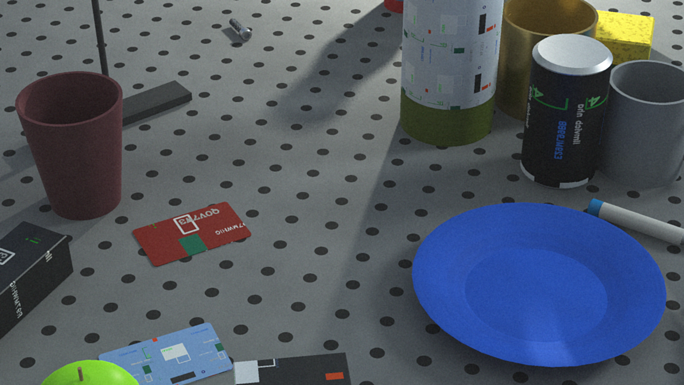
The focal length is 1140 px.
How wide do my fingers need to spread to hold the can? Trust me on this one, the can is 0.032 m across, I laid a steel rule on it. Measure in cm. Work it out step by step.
Physical span = 3.2 cm, as given
No estimate is needed, so the answer is 3.2 cm.
